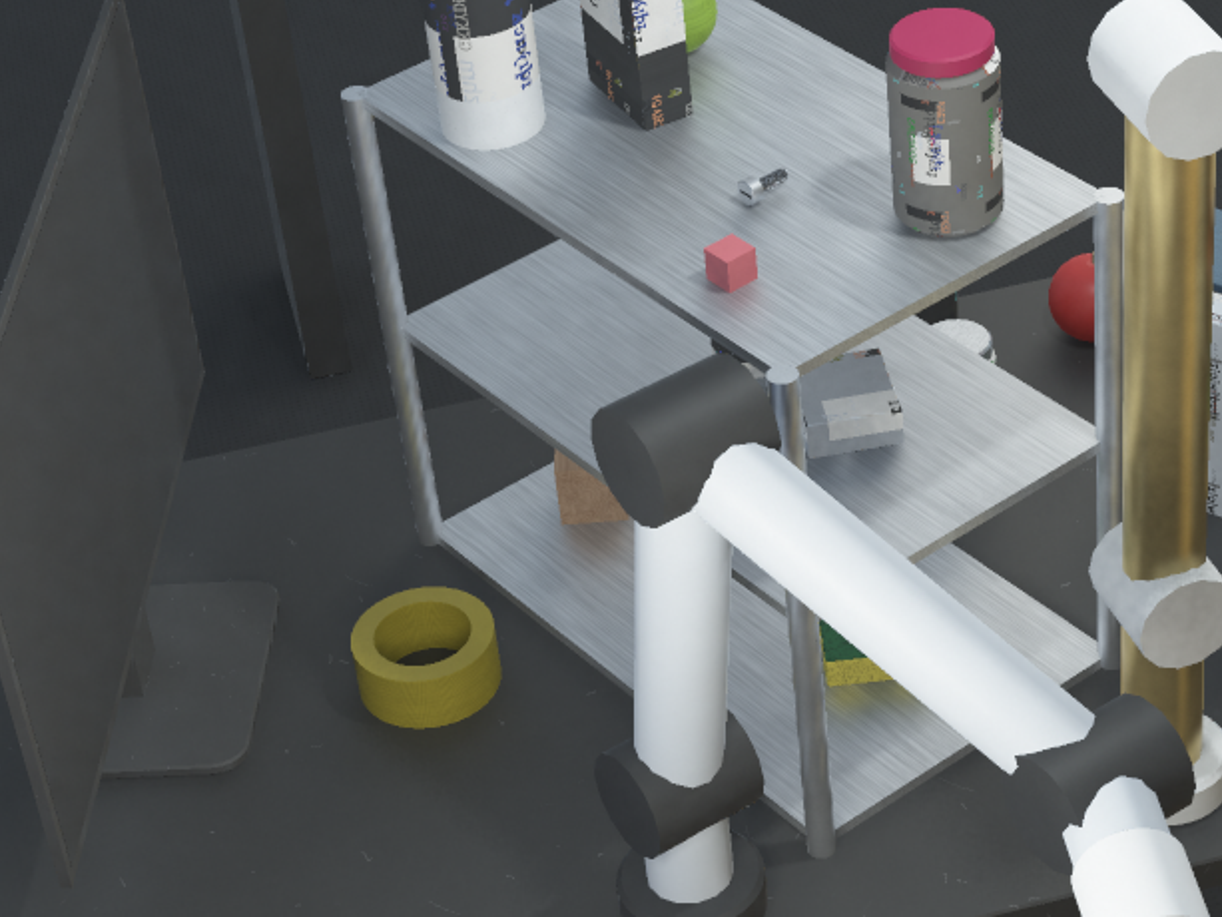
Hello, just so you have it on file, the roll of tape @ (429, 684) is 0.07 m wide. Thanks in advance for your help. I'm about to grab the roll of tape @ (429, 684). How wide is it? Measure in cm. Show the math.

Real size = 7.0 cm (your figure)
There's nothing to calculate: the width is 7.0 cm.
